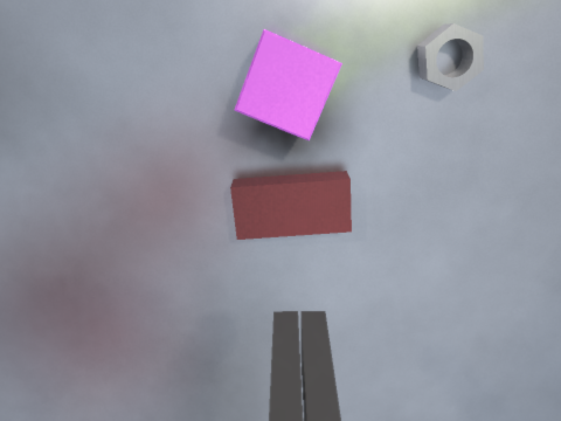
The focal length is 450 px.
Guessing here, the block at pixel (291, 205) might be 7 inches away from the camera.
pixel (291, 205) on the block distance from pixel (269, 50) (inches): 3
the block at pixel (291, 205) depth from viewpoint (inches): 9
